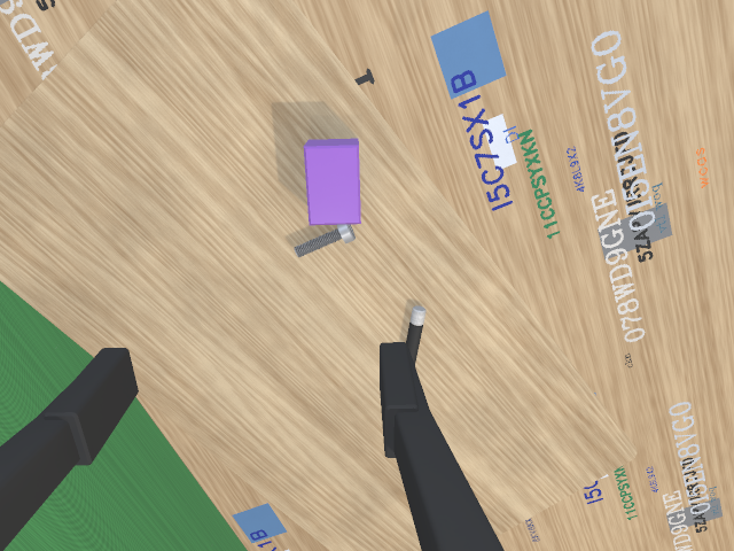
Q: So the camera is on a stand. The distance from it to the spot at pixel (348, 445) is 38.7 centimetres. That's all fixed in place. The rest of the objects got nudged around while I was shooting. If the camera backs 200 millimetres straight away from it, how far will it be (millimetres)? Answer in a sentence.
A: That comes to 587 millimetres.
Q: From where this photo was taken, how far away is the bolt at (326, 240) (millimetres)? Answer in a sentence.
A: That's 310 millimetres.
